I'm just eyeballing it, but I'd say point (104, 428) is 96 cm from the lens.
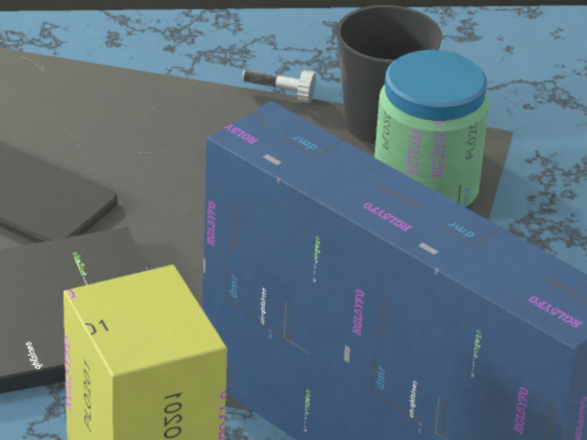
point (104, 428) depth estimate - 119.2 cm
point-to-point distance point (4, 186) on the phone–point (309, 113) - 24.7 cm
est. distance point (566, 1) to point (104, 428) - 200.4 cm
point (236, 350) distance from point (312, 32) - 44.4 cm
